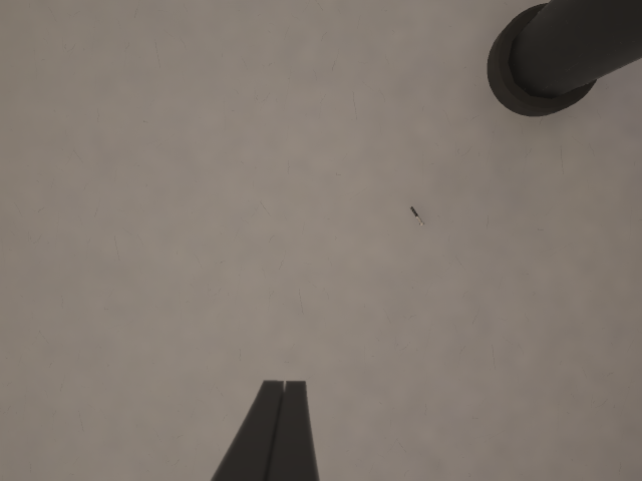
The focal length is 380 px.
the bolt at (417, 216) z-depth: 36.3 centimeters.
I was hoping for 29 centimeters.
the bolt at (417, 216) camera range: 36.3 centimeters.
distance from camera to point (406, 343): 38.1 centimeters.
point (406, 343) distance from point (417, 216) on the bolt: 12.5 centimeters.
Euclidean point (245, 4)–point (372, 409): 41.2 centimeters.
